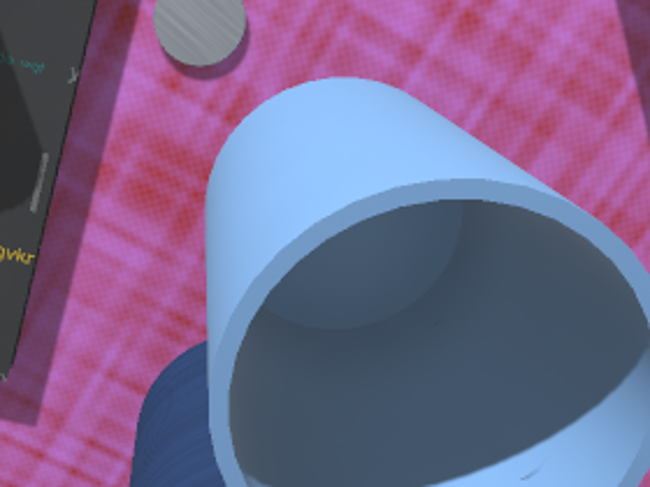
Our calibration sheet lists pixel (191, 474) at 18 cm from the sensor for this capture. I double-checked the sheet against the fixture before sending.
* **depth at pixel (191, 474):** 18 cm
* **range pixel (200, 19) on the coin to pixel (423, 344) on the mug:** 10 cm
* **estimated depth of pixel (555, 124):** 23 cm
